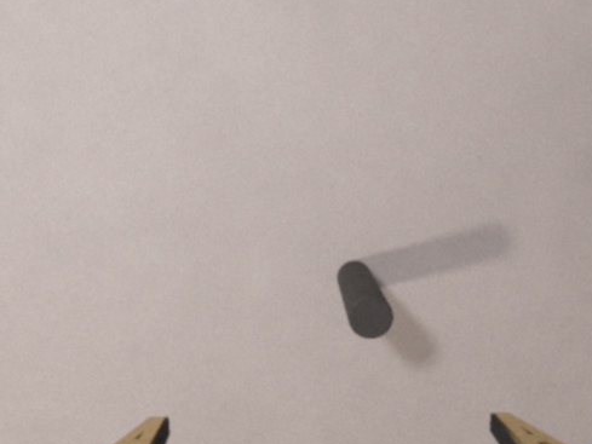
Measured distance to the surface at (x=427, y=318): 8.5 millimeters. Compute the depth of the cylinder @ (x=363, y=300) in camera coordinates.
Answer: about 236 millimeters
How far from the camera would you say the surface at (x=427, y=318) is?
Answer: I think there's been a mix-up: it looks like 317 millimeters, not 8.5 millimeters.
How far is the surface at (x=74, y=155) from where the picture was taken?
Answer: about 305 millimeters
